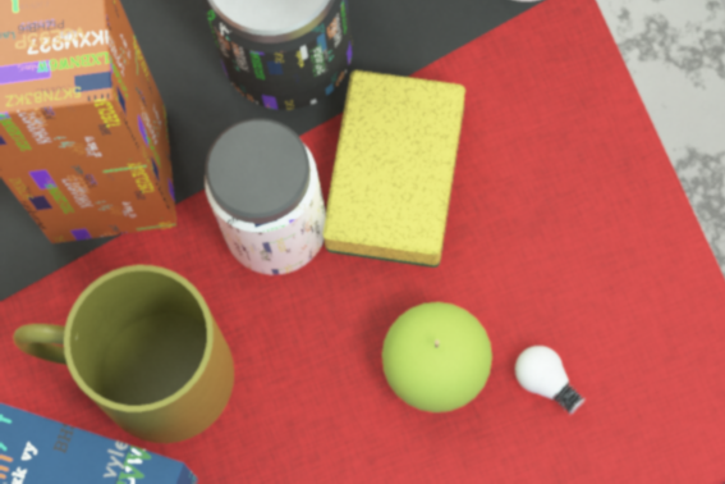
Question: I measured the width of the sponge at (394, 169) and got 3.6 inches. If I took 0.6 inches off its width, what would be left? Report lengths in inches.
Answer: 3 inches

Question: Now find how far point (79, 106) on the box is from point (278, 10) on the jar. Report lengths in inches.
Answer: around 8.3 inches

